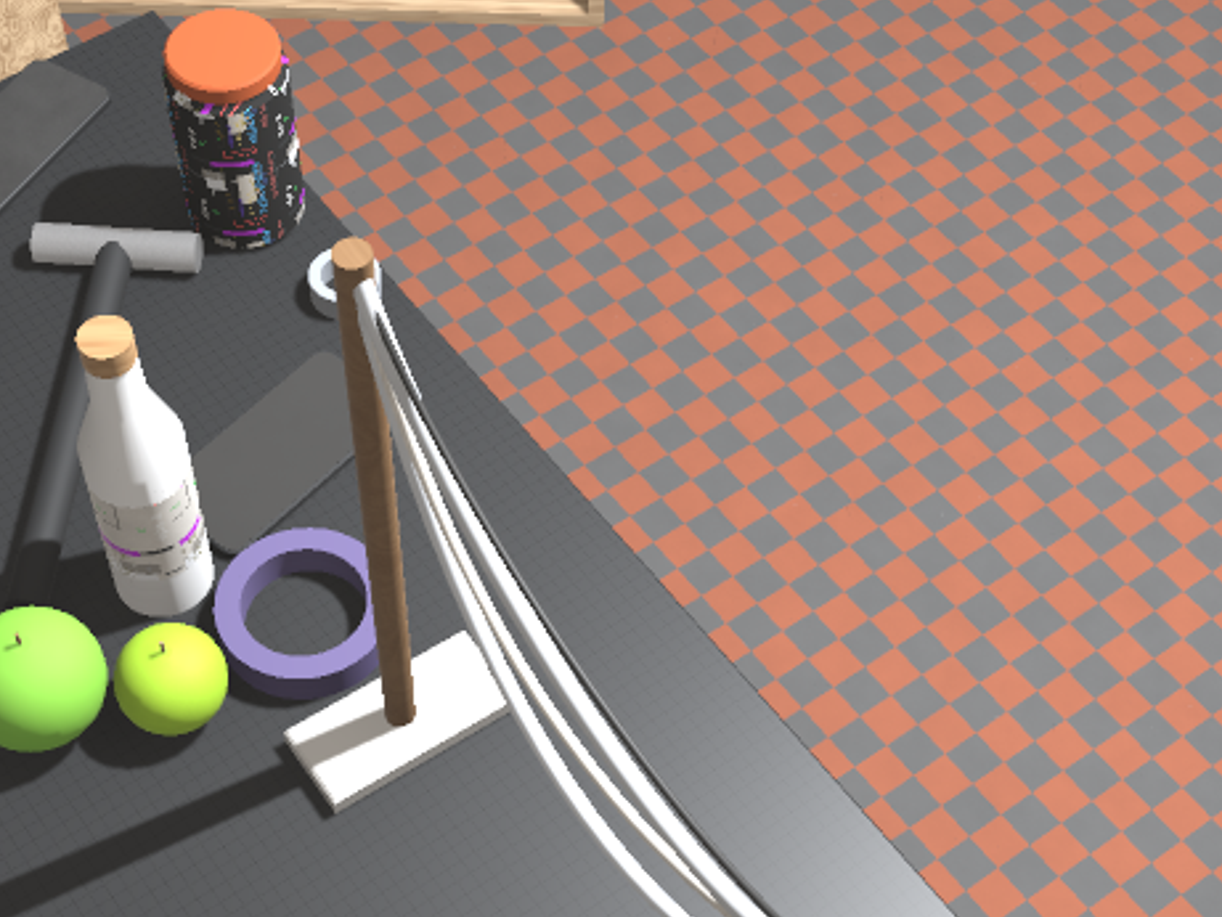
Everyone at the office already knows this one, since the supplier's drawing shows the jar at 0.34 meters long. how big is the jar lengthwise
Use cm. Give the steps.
Physical size = 34.0 cm (your figure)
So the length is 34.0 cm.
